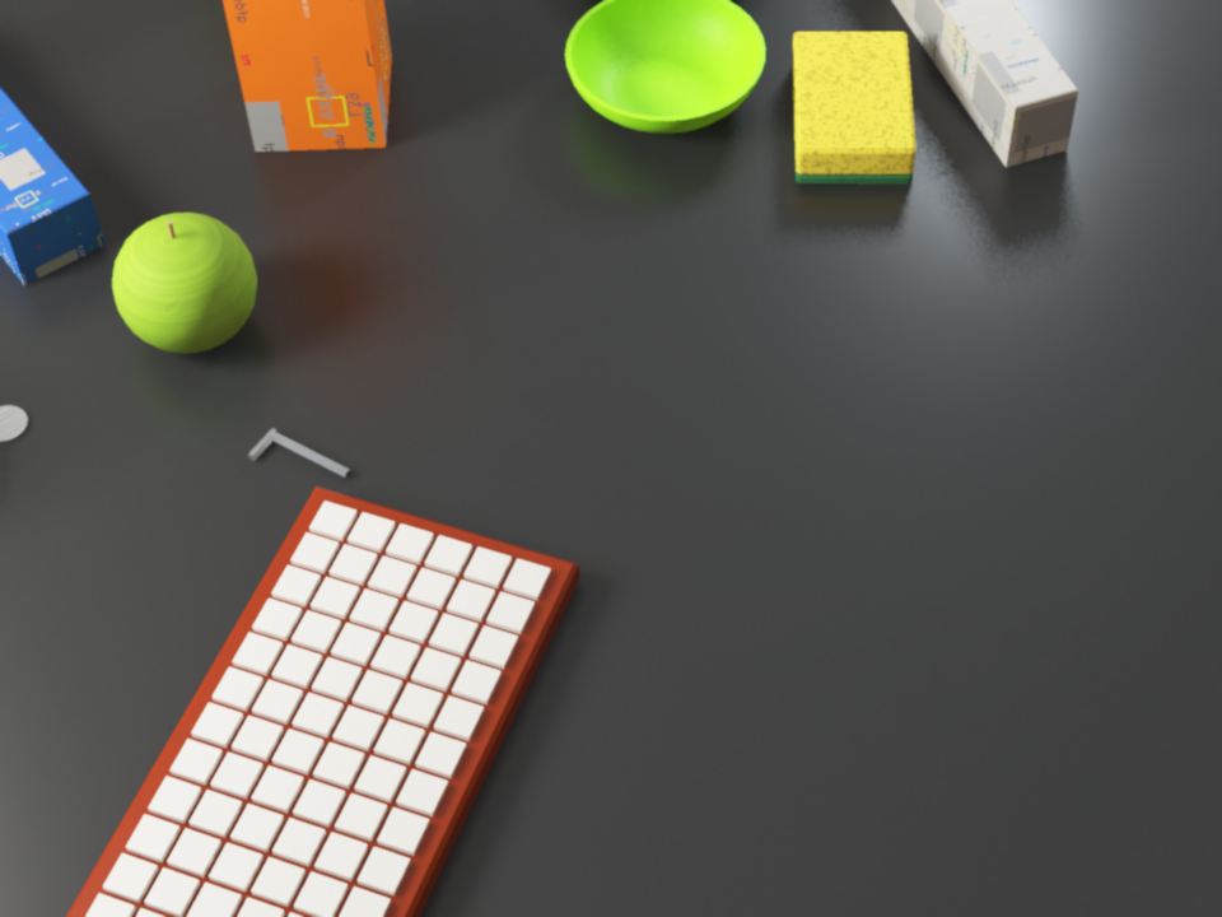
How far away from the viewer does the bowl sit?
118.7 cm.
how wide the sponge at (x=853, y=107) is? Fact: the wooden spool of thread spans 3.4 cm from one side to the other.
6.1 cm.
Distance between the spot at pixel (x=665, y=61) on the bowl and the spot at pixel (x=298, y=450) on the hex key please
31.9 cm.
